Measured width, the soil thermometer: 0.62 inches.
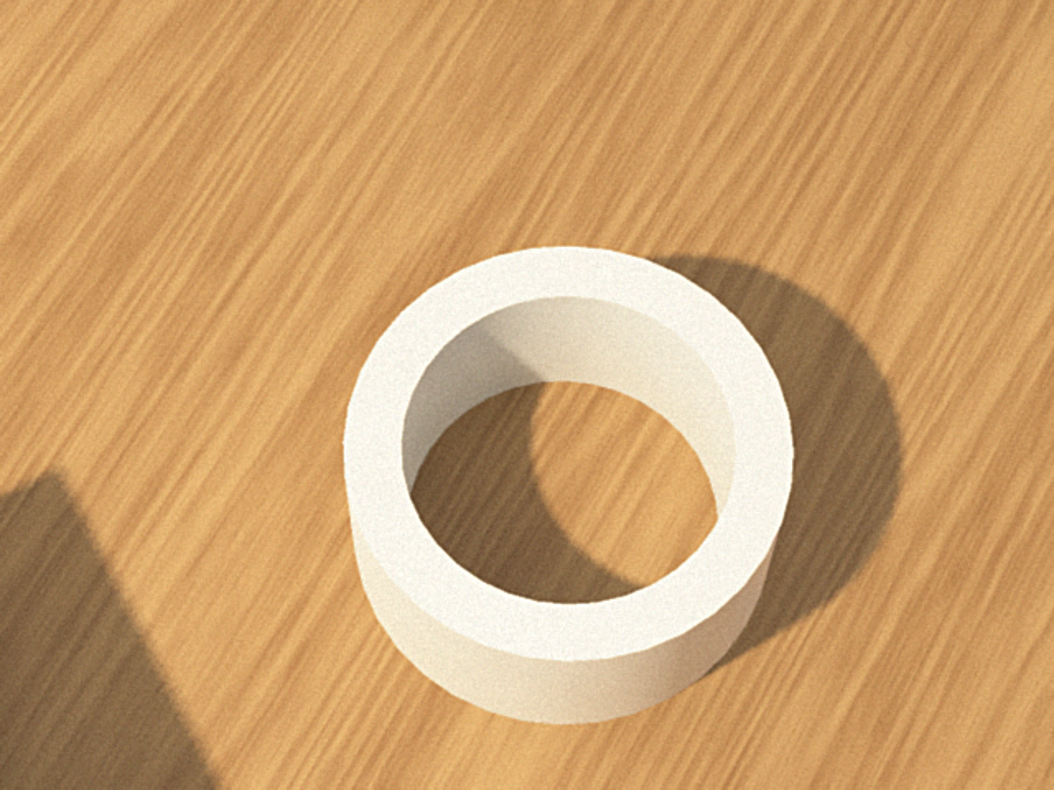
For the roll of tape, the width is 3.9 inches.
